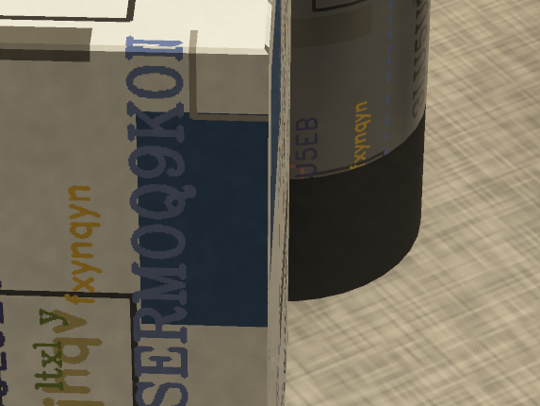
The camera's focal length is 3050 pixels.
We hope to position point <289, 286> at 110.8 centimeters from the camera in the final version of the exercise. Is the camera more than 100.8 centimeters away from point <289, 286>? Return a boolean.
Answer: false
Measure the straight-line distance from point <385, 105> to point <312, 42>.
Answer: 3.4 centimeters
